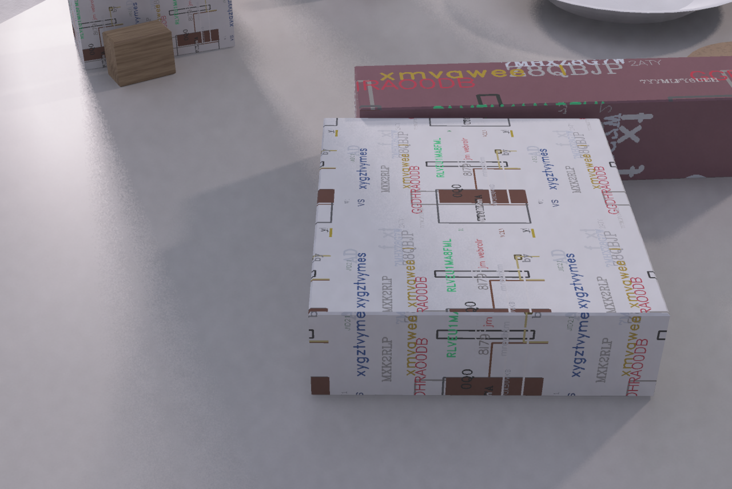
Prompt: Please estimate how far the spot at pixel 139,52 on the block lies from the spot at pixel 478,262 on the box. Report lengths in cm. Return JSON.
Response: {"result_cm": 28.3}

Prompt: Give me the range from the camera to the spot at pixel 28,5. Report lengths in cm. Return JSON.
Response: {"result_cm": 259.9}

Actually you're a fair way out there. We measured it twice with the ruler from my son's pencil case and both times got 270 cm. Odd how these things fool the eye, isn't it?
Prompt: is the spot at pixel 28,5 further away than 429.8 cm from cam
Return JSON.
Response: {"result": false}

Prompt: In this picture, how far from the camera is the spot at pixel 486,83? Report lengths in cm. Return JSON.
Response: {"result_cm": 52.9}

